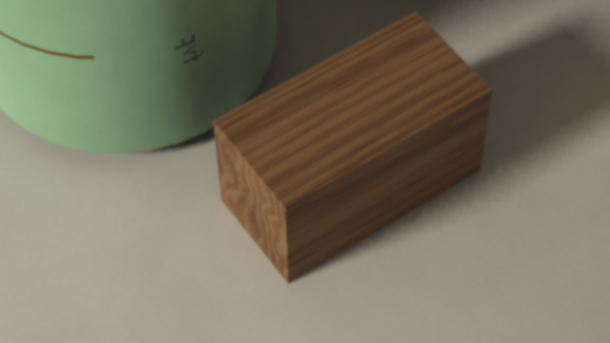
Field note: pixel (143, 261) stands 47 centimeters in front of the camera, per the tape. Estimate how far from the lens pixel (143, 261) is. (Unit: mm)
470 mm.
